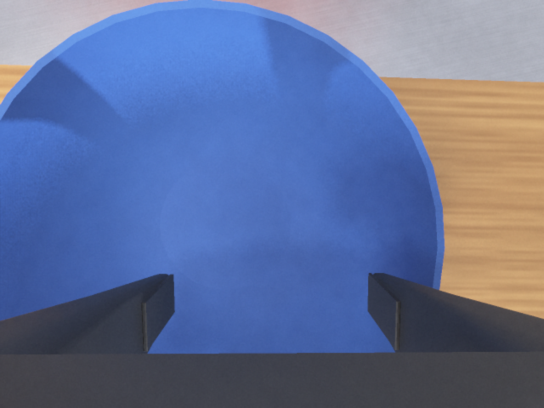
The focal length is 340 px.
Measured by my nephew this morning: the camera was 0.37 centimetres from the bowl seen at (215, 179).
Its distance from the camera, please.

About 19.9 centimetres, going by the photo. Is 0.37 centimetres a typo?

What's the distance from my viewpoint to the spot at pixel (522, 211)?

approx. 21 centimetres

